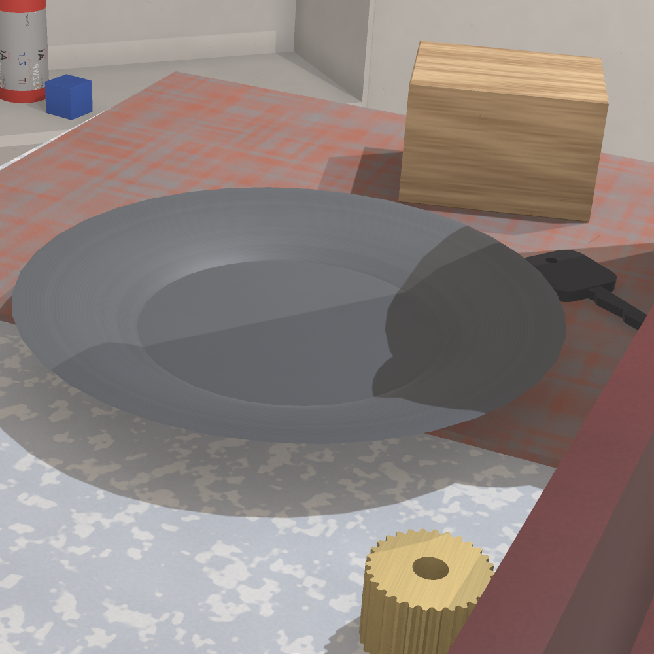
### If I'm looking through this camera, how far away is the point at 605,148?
approx. 1.552 m

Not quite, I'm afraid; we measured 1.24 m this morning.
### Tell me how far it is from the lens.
1.24 m

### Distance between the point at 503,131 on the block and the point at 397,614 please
approx. 0.189 m

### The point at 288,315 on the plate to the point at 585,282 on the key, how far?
approx. 0.077 m

